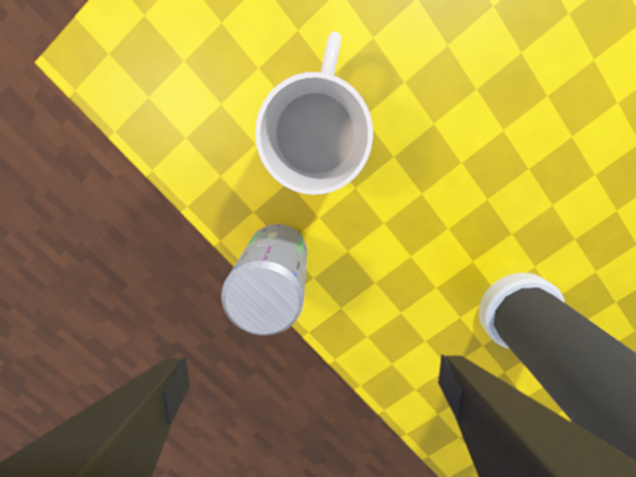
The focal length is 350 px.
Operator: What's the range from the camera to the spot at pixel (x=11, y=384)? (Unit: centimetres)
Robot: 127.4cm
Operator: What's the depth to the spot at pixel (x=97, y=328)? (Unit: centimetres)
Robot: 120.8cm
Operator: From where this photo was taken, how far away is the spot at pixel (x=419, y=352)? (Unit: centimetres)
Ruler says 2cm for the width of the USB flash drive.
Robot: 43.6cm
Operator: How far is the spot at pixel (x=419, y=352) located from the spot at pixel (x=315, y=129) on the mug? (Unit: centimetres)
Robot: 29.2cm
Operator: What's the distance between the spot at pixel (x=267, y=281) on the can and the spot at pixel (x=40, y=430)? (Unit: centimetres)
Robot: 162.2cm
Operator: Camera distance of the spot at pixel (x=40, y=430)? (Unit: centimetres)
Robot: 133.6cm
